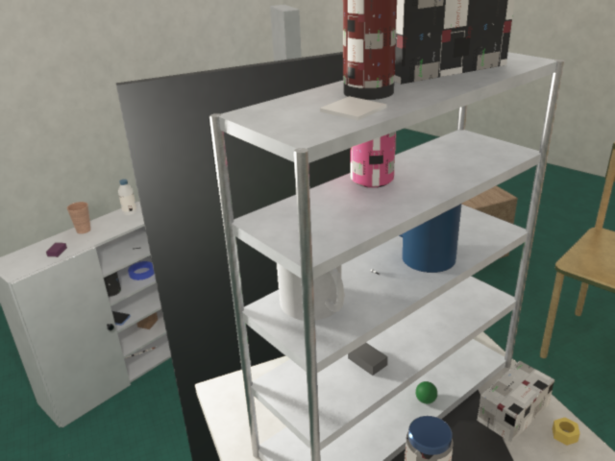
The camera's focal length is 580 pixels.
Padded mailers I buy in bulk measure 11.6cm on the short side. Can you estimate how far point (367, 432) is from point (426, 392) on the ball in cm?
12.6 cm

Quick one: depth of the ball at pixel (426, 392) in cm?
102.4 cm

